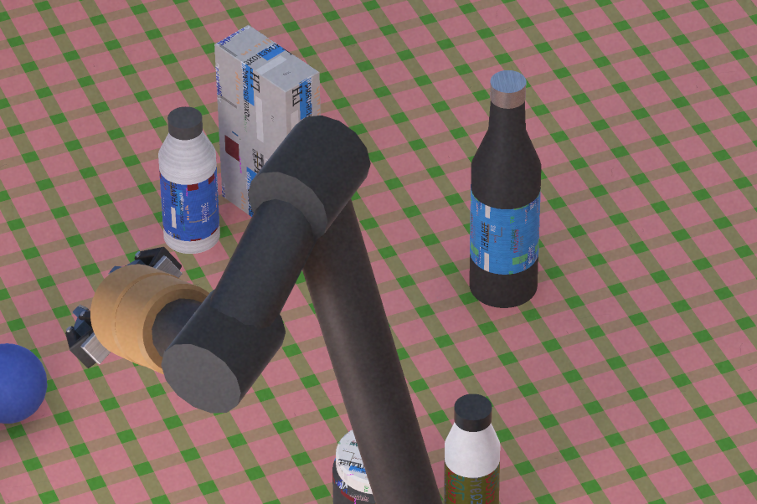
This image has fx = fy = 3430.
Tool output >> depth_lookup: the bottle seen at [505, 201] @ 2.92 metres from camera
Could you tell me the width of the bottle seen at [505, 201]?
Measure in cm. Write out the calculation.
Depth ≈ 292.0 cm, as given
Endpoints: (470, 188), (540, 189)
Span in the image = √((540 − 470)² + (189 − 188)²) = 70 px
True span = depth × span in the image / focal length = 292.0 × 70 / 3430 = 6.0 cm
